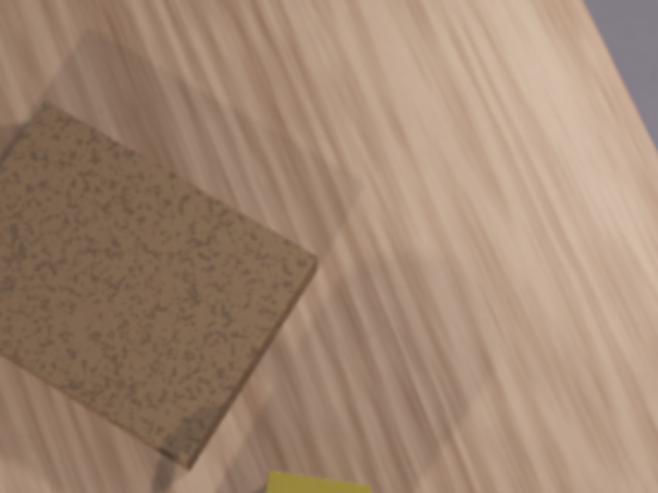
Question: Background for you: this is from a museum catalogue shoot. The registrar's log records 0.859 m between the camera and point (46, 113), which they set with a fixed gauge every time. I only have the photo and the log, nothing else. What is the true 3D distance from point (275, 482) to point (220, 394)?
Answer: roughly 0.05 m

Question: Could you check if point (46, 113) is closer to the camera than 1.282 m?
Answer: yes

